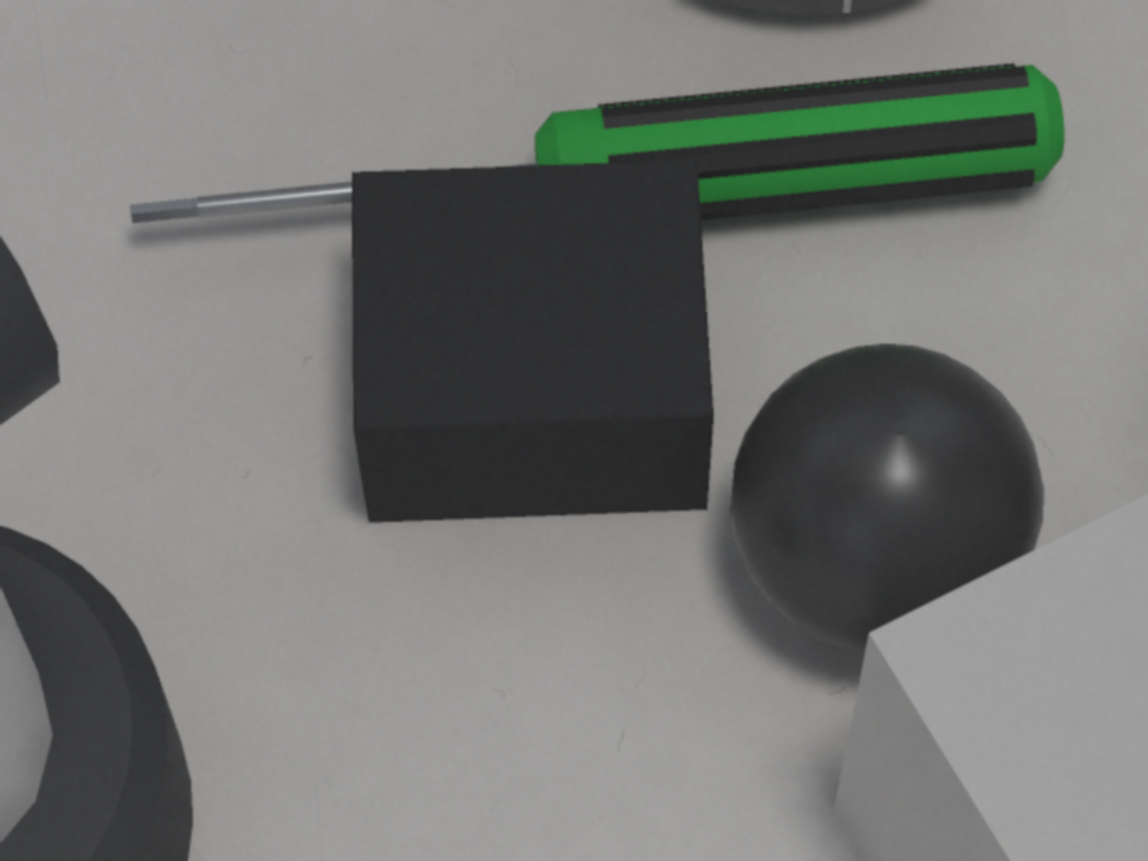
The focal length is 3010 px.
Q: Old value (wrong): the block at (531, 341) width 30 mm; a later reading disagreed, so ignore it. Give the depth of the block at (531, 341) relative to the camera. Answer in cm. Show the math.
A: True span ≈ 4.9 cm
Edge pixels: (353, 347), (708, 334)
Span in the image = √((708 - 353)² + (347 - 334)²) = 355 px
Distance = focal length × true span / span in the image = 3010 × 4.9 / 355 = 41.5 cm
